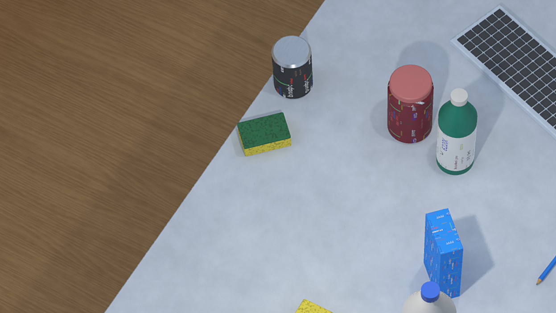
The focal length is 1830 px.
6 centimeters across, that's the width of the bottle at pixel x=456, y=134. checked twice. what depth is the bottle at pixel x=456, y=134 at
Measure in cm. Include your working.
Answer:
Physical size ≈ 6.0 cm (from the question)
Opposite edges: (437, 130), (476, 133)
Size in pixels = √((476 - 437)² + (133 - 130)²) = 39 px
Depth = focal length · physical size / size in pixels = 1830 · 6.0 / 39 = 281.5 cm
